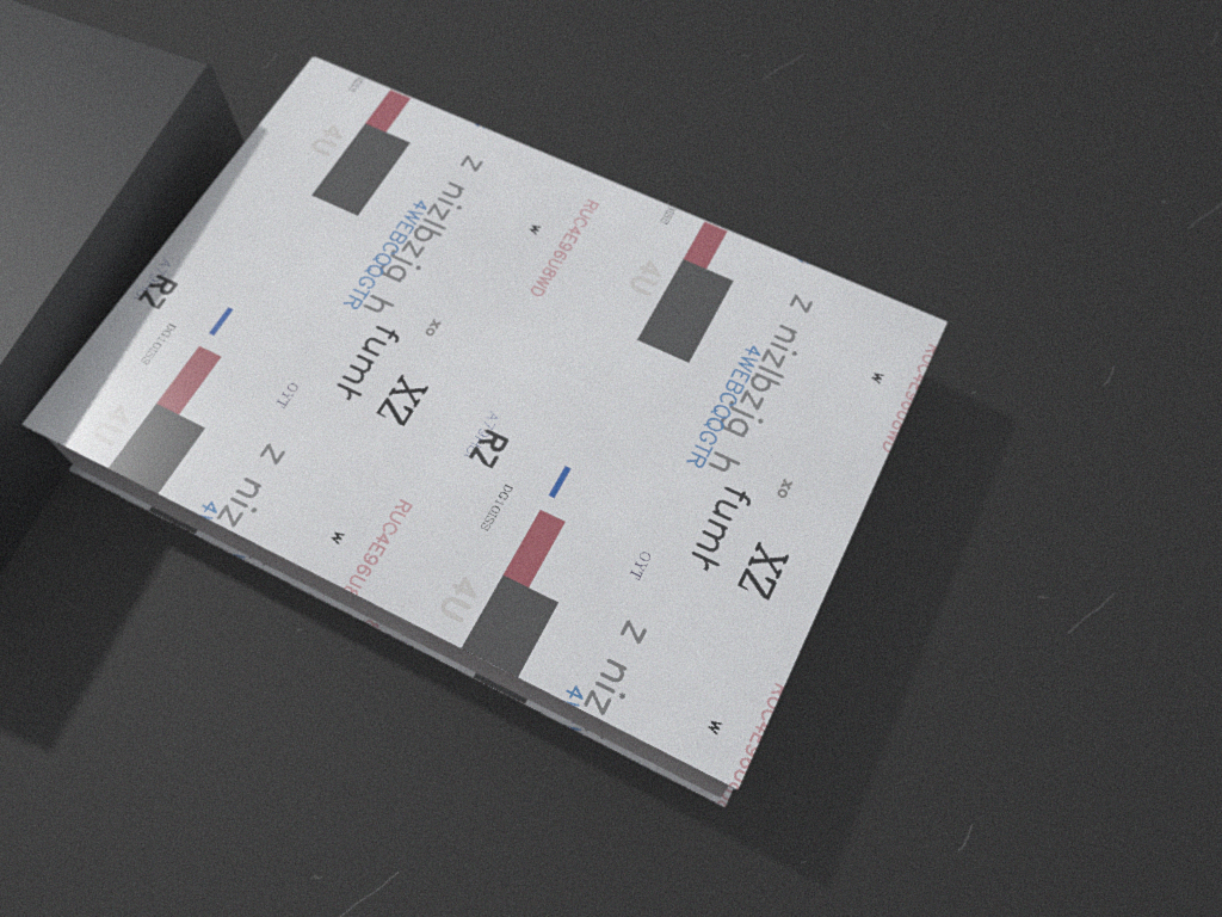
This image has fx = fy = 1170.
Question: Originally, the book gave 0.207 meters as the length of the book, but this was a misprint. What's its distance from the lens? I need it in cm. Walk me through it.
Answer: Actual size ≈ 21.5 cm
Edges: (154, 259), (837, 565)
Size in pixels = √((837 − 154)² + (565 − 259)²) = 748 px
Distance = focal length × actual size ÷ size in pixels = 1170 × 21.5 ÷ 748 = 33.6 cm
